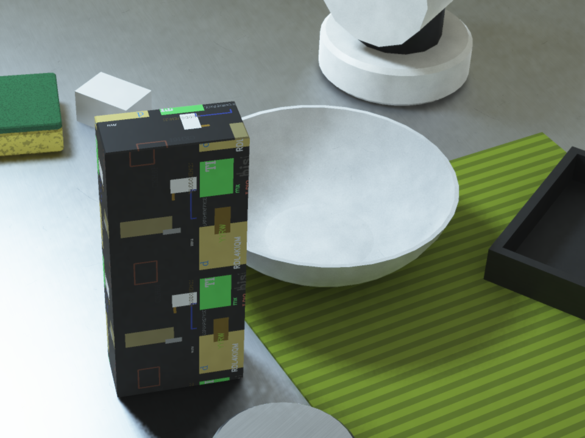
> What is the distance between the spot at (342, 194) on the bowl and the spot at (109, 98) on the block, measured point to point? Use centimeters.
20.1 cm.
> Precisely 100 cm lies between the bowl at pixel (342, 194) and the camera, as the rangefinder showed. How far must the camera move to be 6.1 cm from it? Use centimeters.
93.9 cm.
